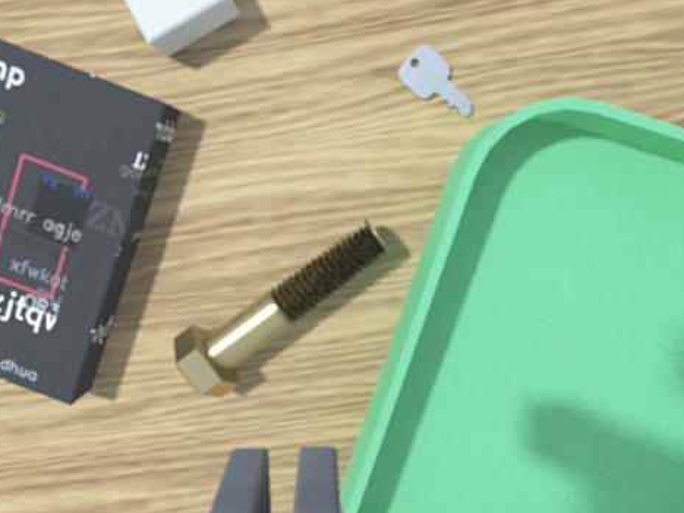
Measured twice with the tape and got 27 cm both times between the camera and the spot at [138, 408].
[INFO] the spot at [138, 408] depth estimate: 27 cm
